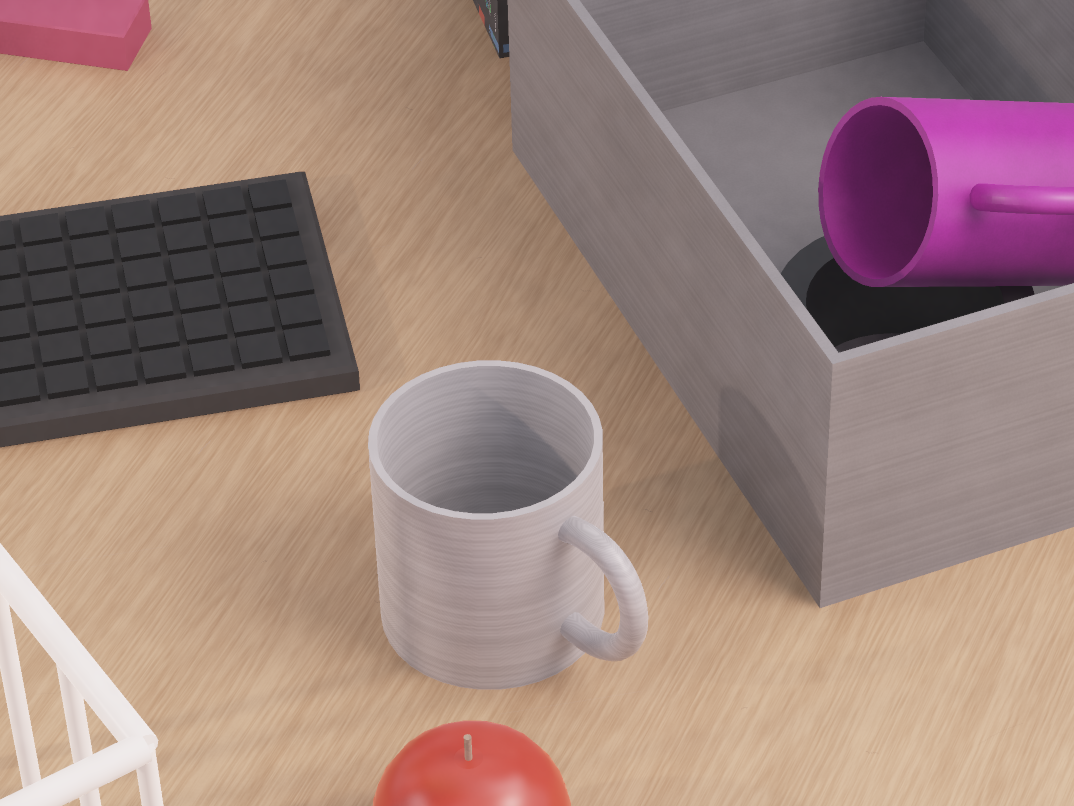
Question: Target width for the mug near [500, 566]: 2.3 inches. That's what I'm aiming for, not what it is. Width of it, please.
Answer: About 3.3 inches.

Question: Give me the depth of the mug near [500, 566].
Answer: About 45.5 inches.

